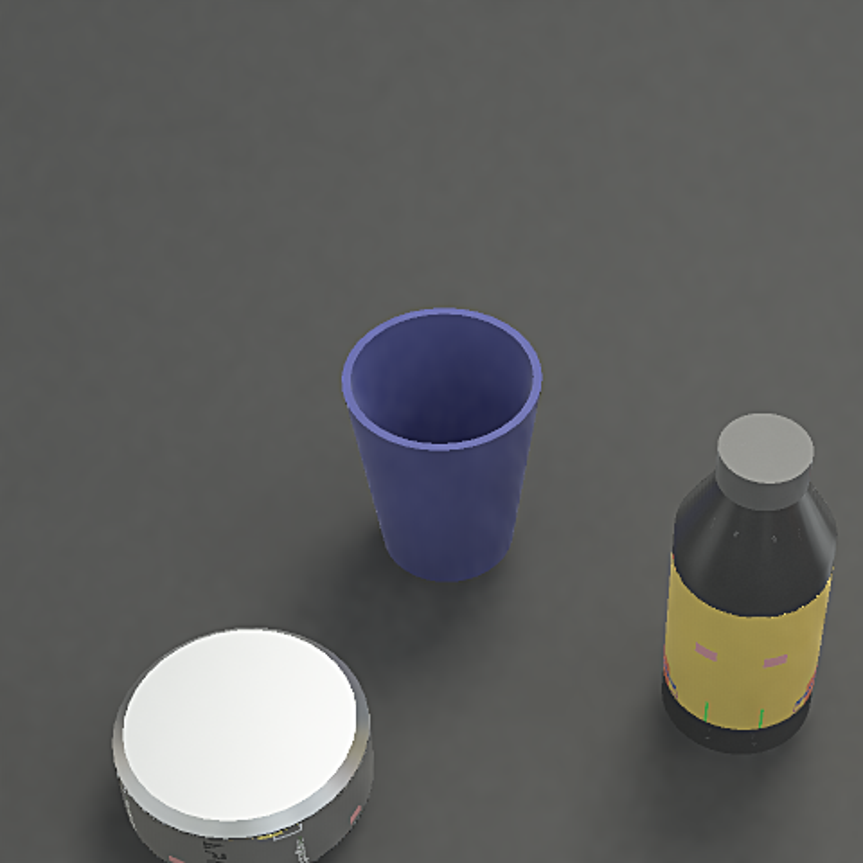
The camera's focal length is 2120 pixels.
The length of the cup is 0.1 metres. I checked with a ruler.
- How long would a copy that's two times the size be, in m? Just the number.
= 0.2
